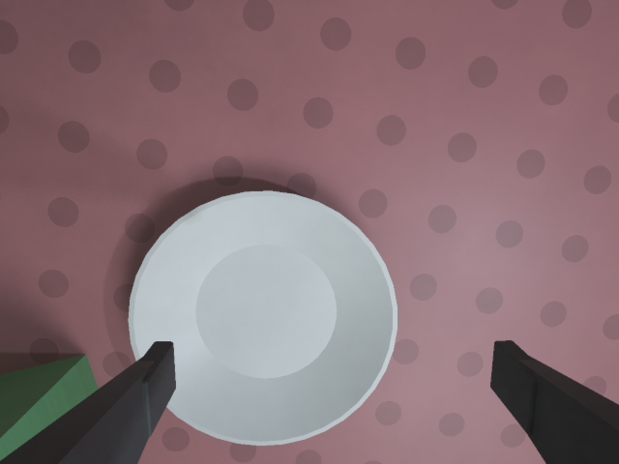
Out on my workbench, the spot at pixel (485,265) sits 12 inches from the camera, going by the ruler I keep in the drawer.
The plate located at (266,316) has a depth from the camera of 12 inches.
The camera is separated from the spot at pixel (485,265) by 12 inches.
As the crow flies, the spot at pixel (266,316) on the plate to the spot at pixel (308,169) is 4 inches.
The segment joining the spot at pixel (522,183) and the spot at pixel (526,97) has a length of 2 inches.
